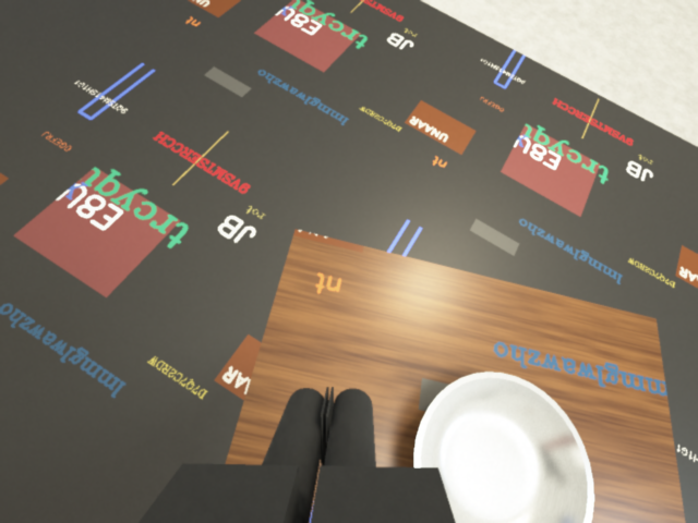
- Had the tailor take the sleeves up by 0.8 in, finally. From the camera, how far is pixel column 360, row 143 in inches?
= 11.6
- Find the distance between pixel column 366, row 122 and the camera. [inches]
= 12
